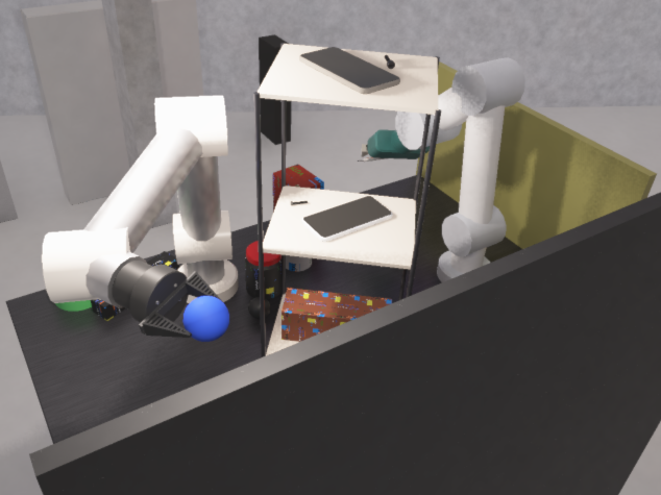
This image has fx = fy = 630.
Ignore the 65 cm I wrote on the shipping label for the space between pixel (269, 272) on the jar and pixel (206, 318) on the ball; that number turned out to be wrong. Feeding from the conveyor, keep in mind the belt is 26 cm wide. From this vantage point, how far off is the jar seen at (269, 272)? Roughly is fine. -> 122 cm
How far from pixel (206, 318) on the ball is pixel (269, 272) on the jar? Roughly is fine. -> 47 cm
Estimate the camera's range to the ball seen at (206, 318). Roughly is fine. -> 76 cm
